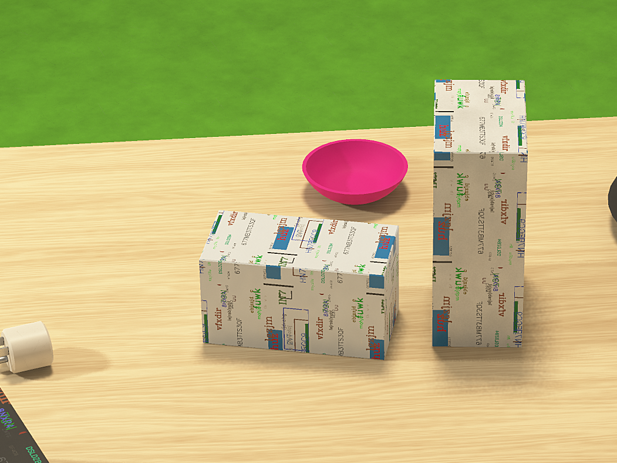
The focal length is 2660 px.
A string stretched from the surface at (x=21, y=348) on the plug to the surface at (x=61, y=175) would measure 0.26 meters.
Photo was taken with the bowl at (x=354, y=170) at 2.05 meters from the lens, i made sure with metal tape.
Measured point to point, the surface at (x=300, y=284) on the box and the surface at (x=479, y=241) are 0.13 meters apart.
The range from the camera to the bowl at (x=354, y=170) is 2.05 meters.
